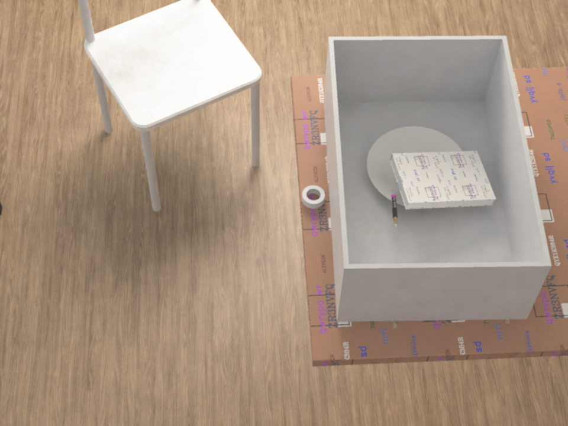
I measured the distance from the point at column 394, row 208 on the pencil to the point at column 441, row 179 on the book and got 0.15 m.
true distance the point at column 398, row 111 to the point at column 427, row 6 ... 1.95 m.
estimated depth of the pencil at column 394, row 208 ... 2.66 m.
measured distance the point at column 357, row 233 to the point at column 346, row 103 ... 0.44 m.
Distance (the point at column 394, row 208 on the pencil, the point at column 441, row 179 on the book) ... 0.15 m.
